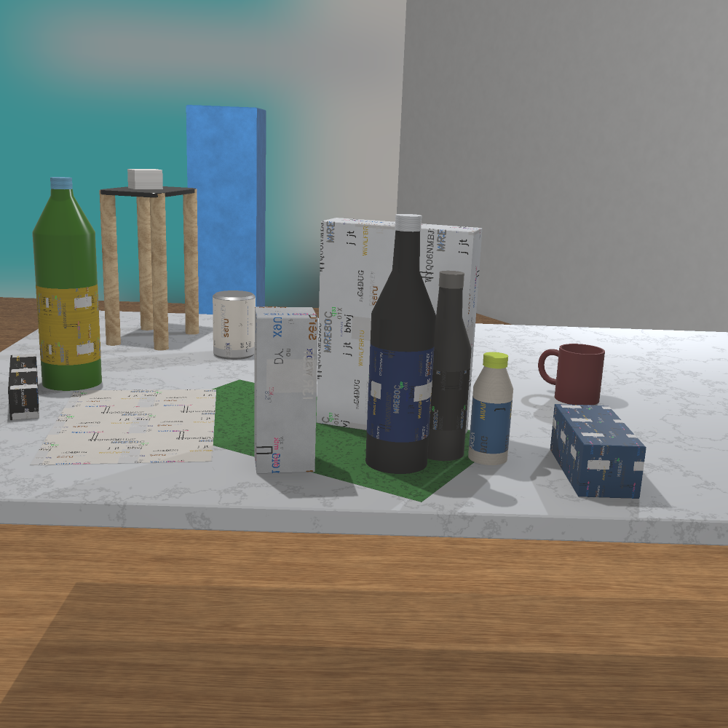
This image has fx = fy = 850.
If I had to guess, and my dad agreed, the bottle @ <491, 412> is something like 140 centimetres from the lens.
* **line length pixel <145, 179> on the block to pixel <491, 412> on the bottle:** 82 centimetres
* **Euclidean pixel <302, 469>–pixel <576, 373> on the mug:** 50 centimetres
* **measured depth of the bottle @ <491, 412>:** 103 centimetres
